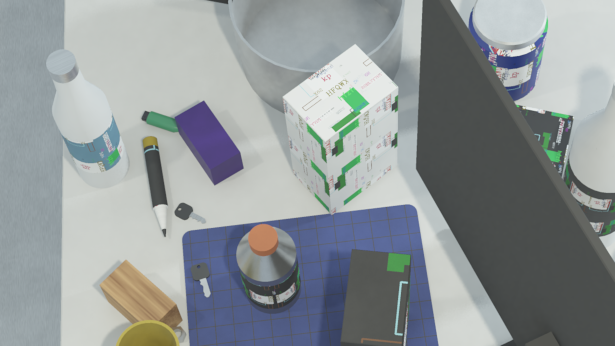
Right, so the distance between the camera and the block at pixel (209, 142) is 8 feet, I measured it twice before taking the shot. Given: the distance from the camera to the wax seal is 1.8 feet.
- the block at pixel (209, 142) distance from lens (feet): 8
